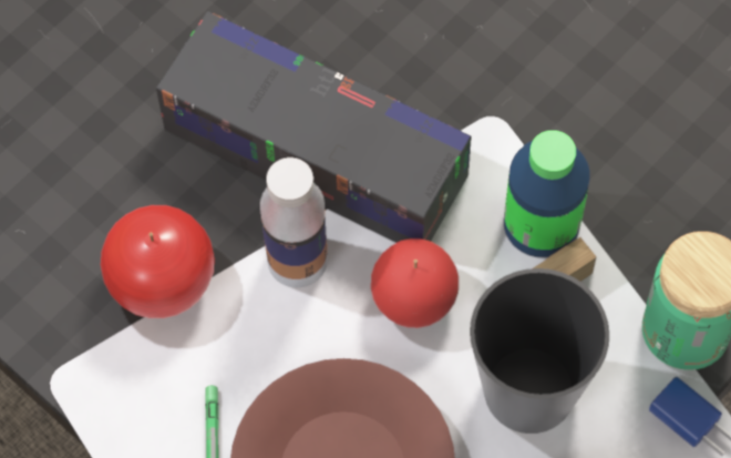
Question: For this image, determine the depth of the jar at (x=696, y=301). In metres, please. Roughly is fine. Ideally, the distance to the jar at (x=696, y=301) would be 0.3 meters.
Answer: It's 1.4 meters away.

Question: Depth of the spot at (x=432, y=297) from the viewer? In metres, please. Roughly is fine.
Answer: It's 1.4 meters away.

